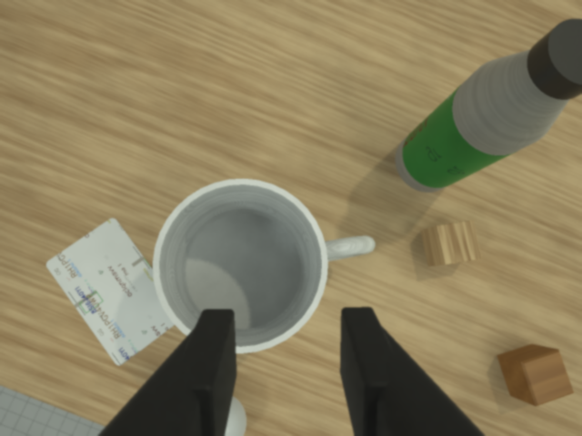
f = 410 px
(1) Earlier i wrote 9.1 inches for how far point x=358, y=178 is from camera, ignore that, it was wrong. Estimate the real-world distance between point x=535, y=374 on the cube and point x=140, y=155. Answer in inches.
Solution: about 12.1 inches
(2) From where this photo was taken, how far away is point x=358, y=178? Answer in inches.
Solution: about 12.1 inches
